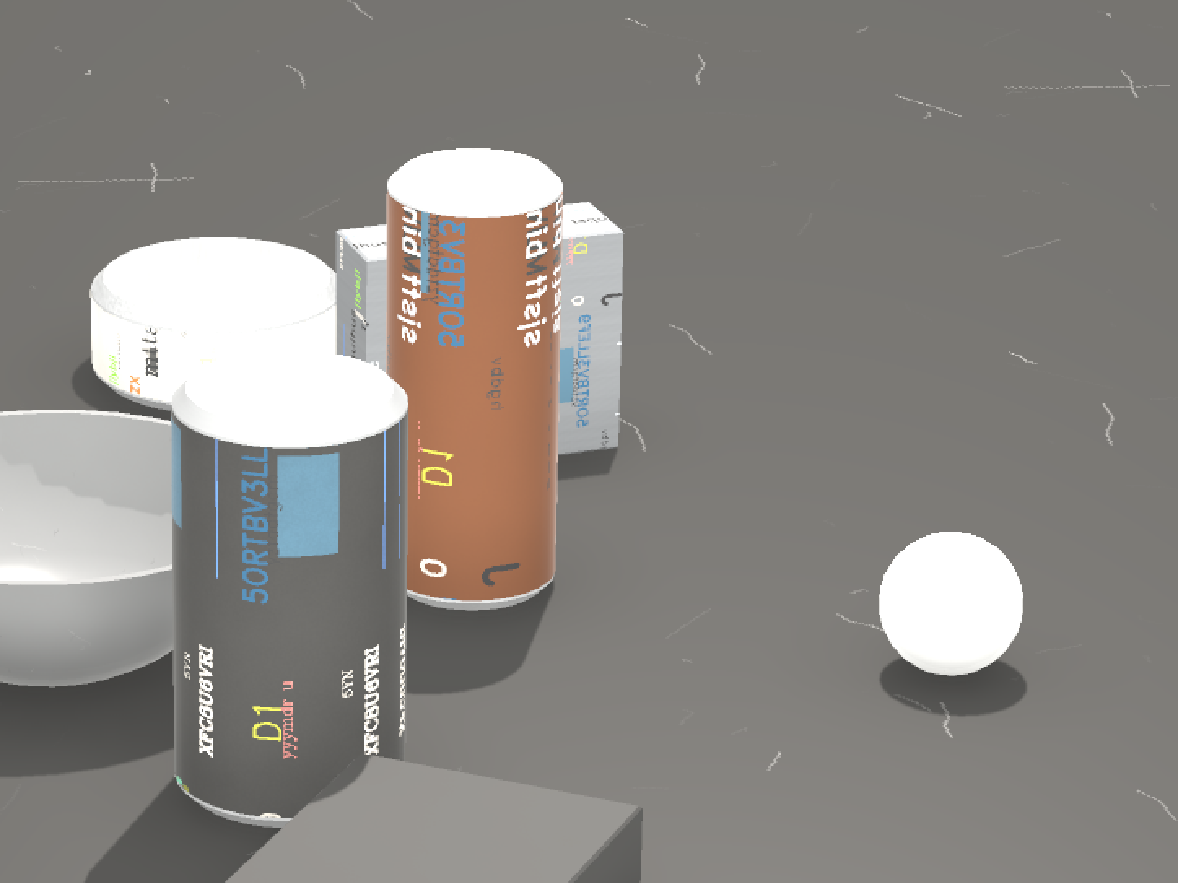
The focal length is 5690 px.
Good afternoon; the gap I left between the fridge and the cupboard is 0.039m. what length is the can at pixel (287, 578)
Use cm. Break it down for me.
Distance ~ 159.8 cm
Endpoints: (289, 350), (289, 818)
Apparent size = 818 - 350 = 468 px
Physical size = distance * apparent size / focal length = 159.8 * 468 / 5690 = 13.1 cm
